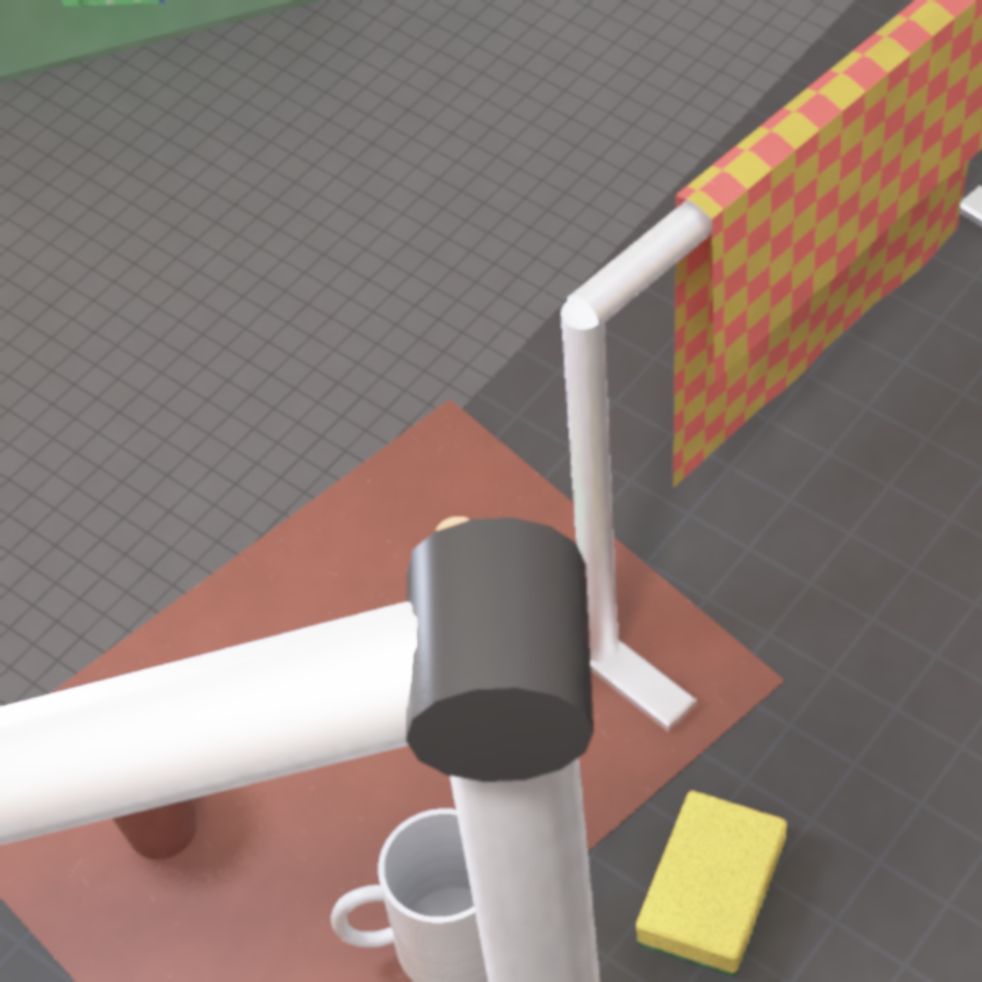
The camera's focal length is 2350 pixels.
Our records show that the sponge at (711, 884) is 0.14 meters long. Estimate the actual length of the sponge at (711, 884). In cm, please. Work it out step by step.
Actual size = 14.0 cm (given)
Answer: 14.0 cm
